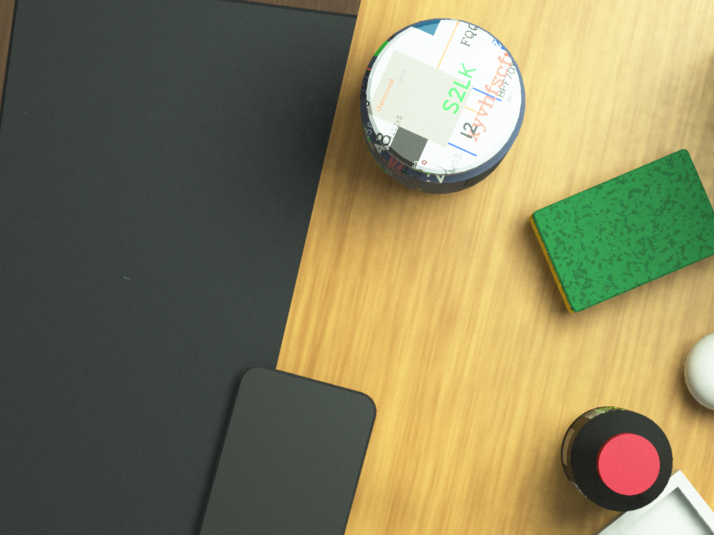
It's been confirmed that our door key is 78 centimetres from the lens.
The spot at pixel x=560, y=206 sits 125.7 centimetres from the camera.
